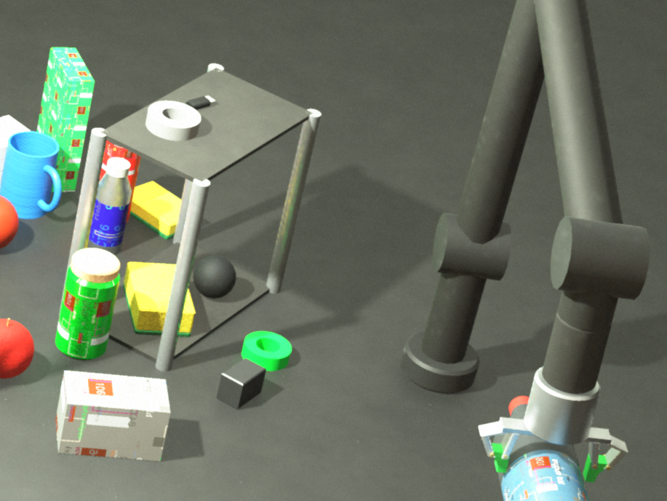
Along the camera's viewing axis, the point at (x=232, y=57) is 4 meters out.
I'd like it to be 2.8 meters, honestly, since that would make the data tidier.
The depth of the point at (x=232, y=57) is 4 meters.
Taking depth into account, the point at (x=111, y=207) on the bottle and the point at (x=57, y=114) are 0.2 meters apart.
